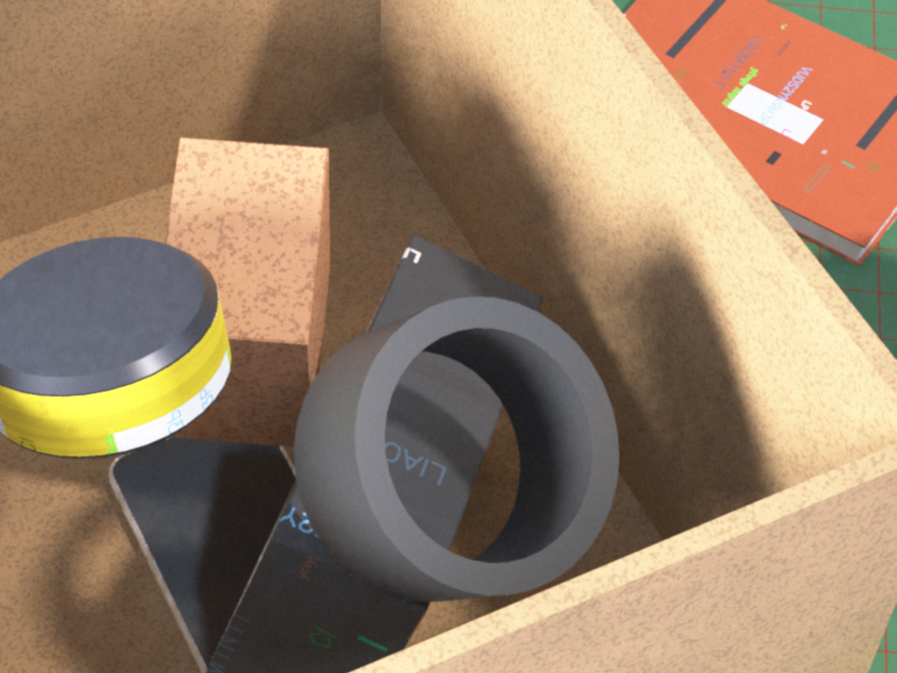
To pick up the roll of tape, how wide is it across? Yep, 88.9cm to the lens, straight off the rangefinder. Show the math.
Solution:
Distance from the camera = 88.9 cm (as stated)
Edge pixels: (306, 513), (609, 400)
Apparent span = sqrt((609 - 306)^2 + (513 - 400)^2) = 323 px
Focal length: about 1980 px
Actual span = distance from the camera * apparent span / focal length = 88.9 * 323 / 1980 = 14.5 cm
